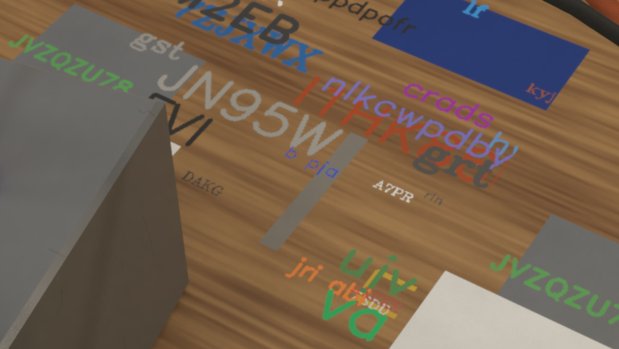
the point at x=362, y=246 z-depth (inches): 21.8
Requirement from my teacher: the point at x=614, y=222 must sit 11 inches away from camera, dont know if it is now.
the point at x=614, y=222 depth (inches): 22
